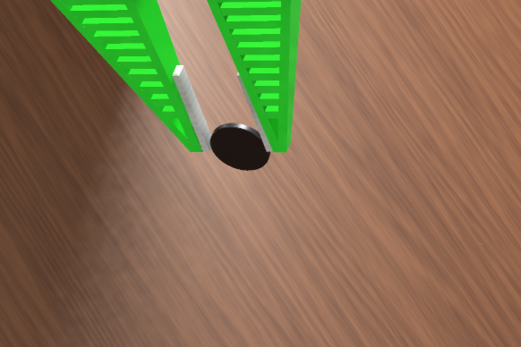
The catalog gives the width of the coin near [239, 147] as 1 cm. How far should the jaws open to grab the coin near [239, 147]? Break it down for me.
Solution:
Actual size = 1.0 cm (as stated)
So the width is 1.0 cm.
